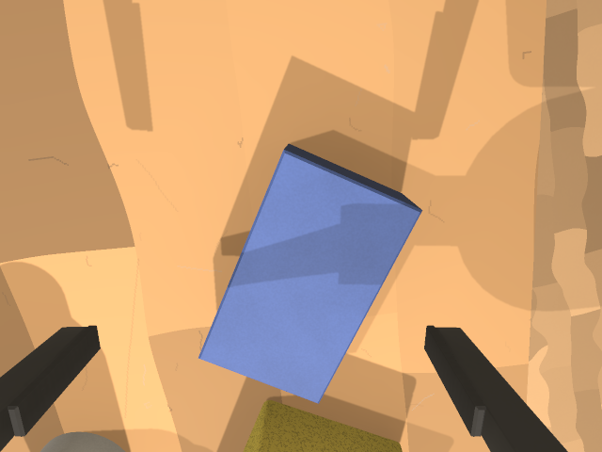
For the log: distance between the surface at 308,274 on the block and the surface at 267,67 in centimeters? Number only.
7.3
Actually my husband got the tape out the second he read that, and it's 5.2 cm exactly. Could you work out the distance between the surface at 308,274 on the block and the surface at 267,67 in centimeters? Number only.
5.2
